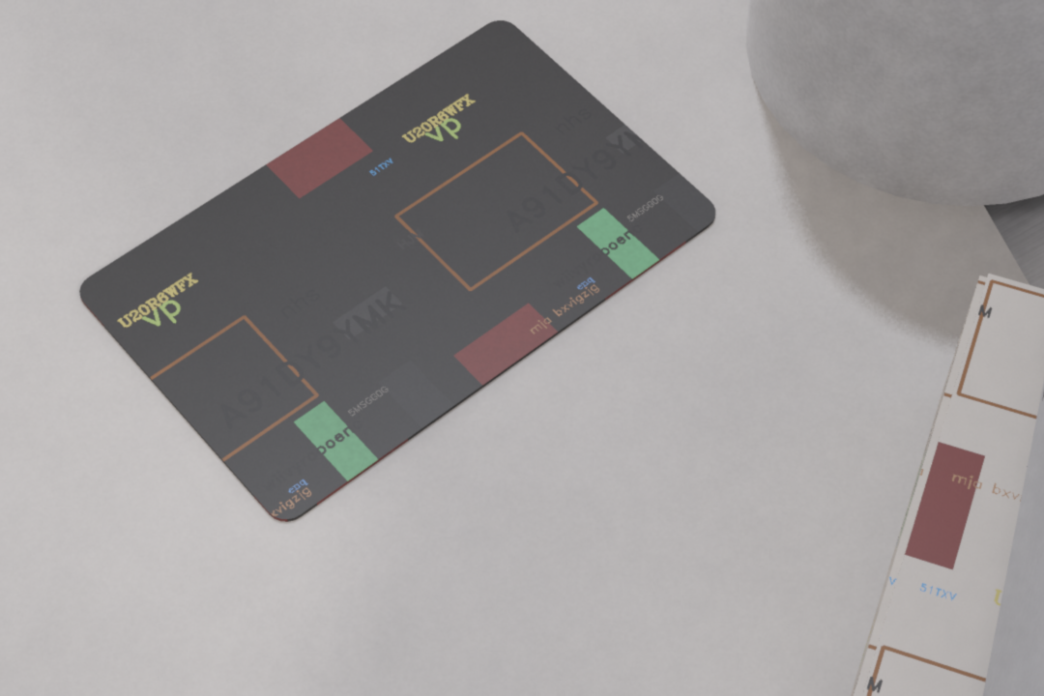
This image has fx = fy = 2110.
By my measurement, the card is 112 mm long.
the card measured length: 112 mm
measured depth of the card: 422 mm
